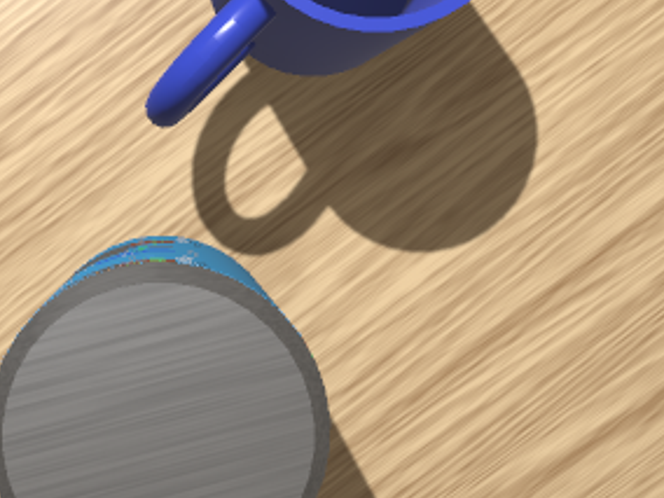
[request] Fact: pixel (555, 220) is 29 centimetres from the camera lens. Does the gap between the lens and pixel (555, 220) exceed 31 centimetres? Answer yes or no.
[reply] No
